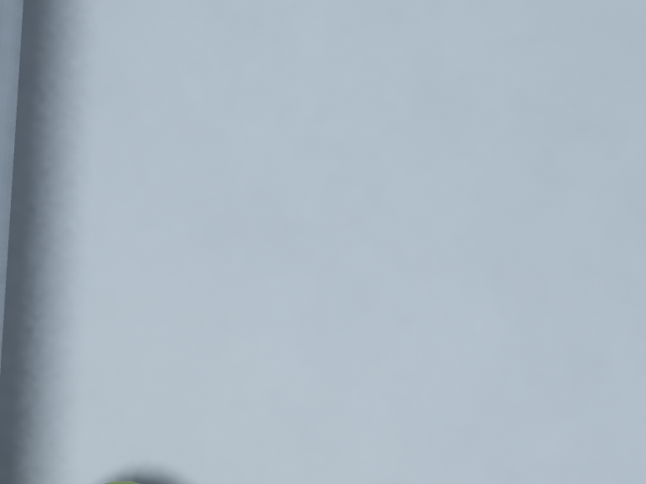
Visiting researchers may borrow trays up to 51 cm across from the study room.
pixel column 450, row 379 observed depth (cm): 77
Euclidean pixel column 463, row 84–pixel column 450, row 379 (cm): 16
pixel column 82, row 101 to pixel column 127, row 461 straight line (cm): 18
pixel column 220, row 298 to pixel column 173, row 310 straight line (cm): 2
